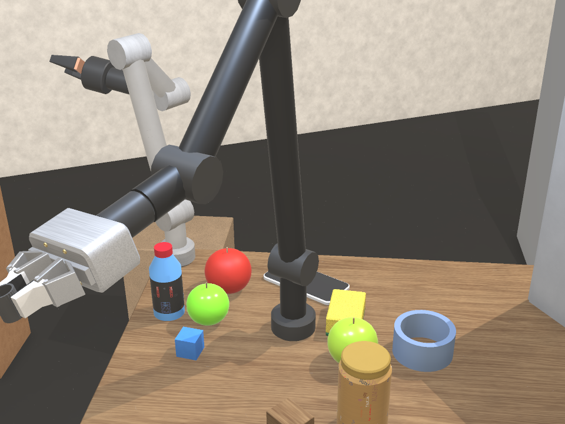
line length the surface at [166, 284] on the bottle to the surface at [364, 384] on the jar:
41 cm
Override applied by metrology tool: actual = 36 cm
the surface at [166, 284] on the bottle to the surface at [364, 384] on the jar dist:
36 cm
